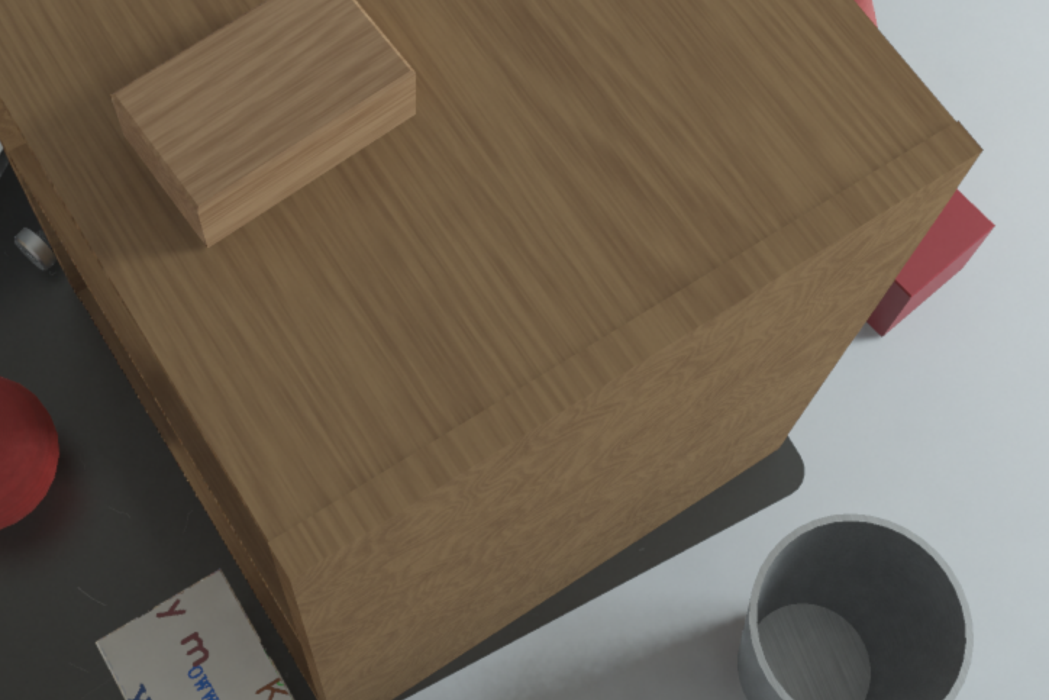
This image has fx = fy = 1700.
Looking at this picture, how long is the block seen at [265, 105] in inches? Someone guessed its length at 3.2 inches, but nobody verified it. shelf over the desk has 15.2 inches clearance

3.1

